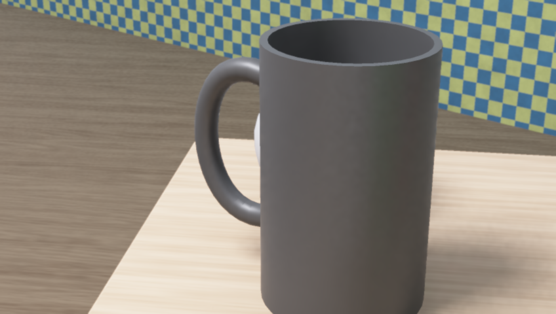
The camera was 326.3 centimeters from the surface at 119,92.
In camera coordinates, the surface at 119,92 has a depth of 326.3 centimeters.
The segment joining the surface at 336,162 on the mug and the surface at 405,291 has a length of 6.1 centimeters.
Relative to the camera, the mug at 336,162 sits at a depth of 29.6 centimeters.
